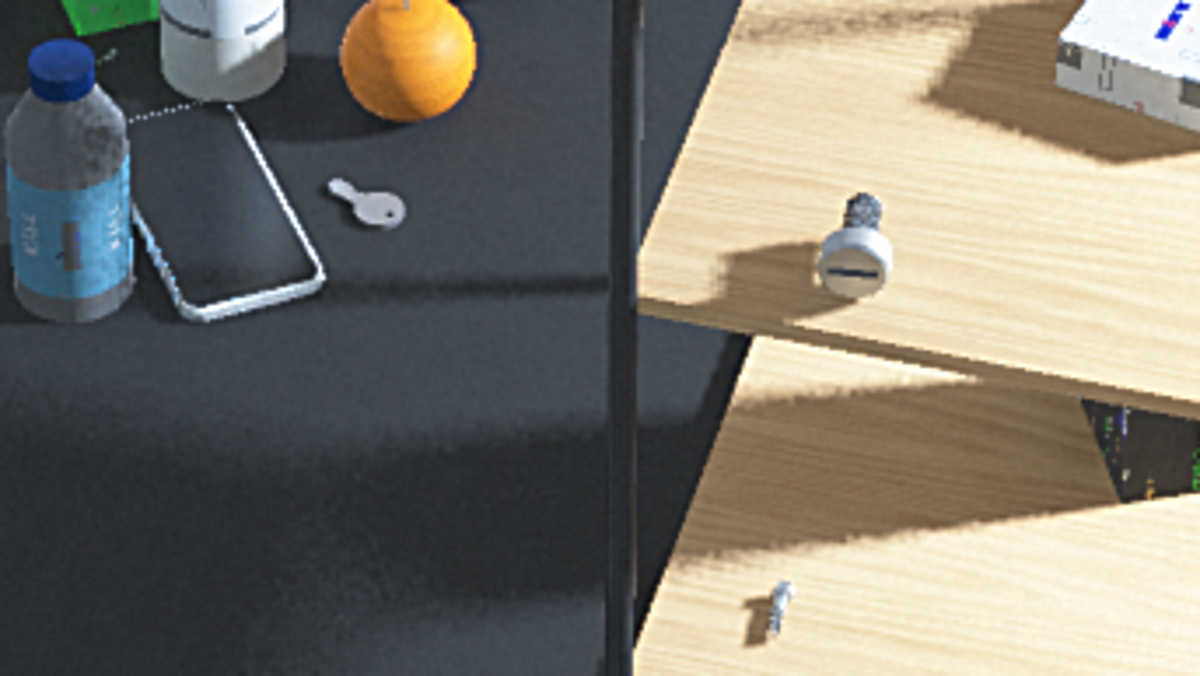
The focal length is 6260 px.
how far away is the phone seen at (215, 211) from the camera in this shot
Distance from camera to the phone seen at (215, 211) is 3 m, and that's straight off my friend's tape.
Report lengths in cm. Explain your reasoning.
Depth = 300.0 cm (as stated)
No estimate is needed, so the answer is 300.0 cm.
